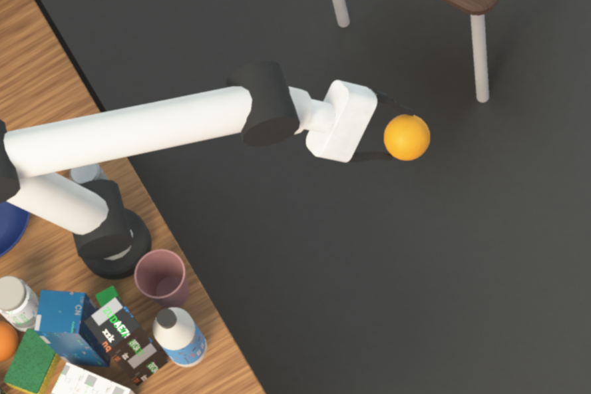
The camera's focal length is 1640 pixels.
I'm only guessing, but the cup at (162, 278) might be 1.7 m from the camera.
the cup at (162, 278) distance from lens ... 2.79 m
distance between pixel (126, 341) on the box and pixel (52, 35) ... 0.71 m
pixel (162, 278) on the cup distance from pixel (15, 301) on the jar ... 0.26 m
